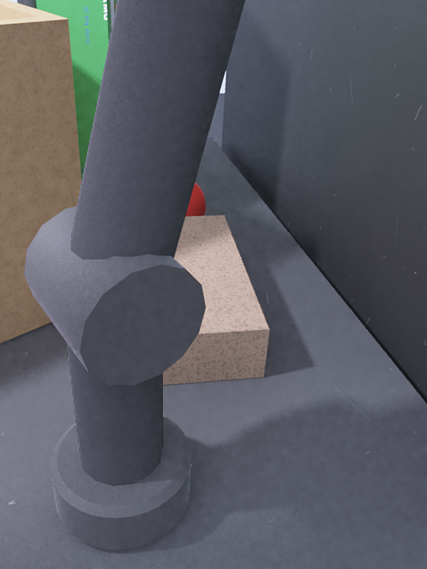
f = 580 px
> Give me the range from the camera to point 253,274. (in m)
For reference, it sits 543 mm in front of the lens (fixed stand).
0.543
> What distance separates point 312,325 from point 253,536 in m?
0.203
